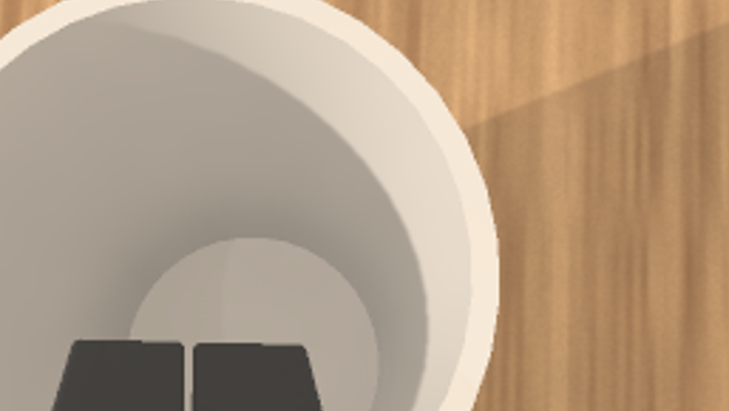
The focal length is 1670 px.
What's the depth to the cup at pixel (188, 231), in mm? 281 millimetres.
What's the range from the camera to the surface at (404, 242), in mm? 233 millimetres.
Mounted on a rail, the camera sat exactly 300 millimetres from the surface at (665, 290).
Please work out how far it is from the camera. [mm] 300 millimetres.
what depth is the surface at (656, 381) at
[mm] 297 millimetres.
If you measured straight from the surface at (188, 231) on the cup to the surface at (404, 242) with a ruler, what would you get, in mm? 61 millimetres.
